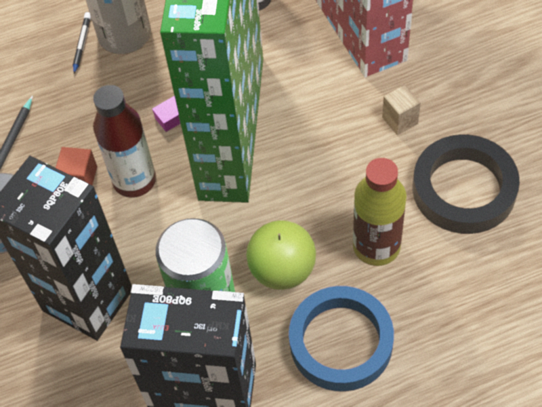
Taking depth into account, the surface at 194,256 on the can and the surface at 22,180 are 170 mm apart.
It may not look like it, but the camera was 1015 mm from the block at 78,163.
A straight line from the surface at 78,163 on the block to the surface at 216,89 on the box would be 219 mm long.
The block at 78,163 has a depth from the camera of 1015 mm.
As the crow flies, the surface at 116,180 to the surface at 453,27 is 410 mm.
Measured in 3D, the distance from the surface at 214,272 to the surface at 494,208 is 291 mm.
